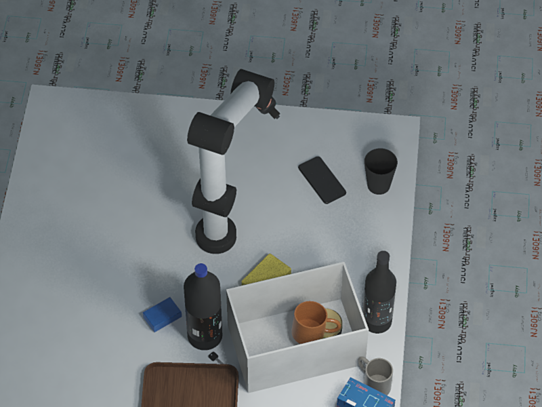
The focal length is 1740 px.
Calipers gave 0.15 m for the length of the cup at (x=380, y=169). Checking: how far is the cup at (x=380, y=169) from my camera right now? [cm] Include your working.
Real size ≈ 15.0 cm (as stated)
Edges: (380, 148), (380, 194)
Size in the image = 194 − 148 = 46 px
Distance from the camera = focal length × real size ÷ size in the image = 1740 × 15.0 ÷ 46 = 567.4 cm
